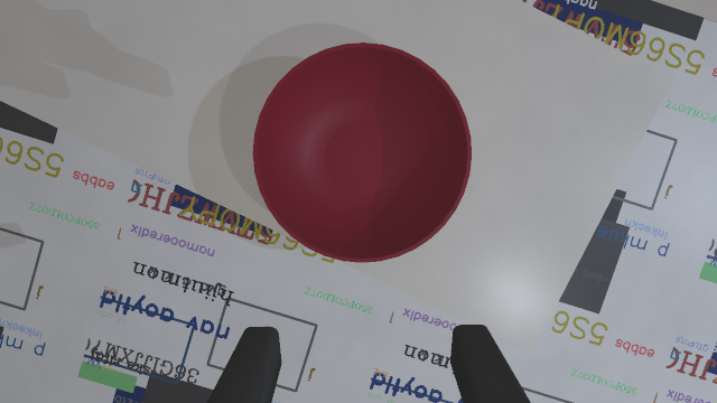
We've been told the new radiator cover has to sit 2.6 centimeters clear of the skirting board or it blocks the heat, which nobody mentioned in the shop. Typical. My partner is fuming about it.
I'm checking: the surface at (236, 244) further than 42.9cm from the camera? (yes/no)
no
